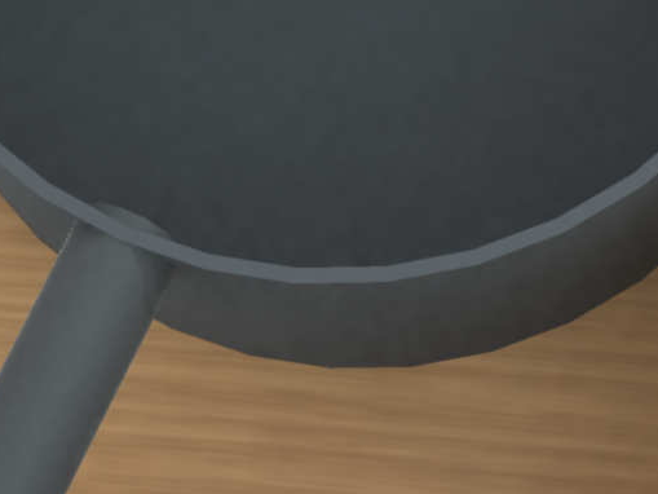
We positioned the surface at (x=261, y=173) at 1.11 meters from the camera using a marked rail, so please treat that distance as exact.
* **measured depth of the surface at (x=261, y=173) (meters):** 1.11
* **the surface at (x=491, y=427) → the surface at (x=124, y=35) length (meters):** 0.08
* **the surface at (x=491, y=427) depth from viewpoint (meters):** 1.1
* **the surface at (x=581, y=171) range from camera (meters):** 1.11
